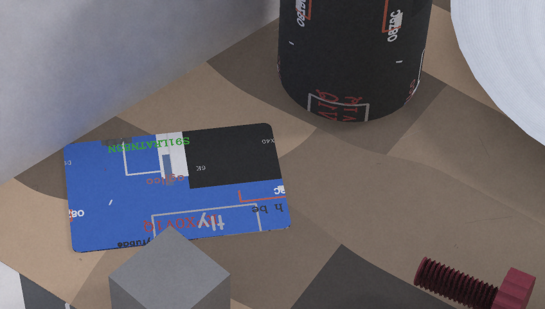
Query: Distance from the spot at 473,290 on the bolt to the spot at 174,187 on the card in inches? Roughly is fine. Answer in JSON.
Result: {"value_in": 5}
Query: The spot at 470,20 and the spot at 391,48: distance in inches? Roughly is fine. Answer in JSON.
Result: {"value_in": 3}
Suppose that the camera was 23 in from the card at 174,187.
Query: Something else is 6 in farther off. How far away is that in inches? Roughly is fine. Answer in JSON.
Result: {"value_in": 29}
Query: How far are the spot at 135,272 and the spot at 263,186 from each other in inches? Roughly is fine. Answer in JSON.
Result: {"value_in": 3}
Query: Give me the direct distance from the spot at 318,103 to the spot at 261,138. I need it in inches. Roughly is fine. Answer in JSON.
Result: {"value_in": 1}
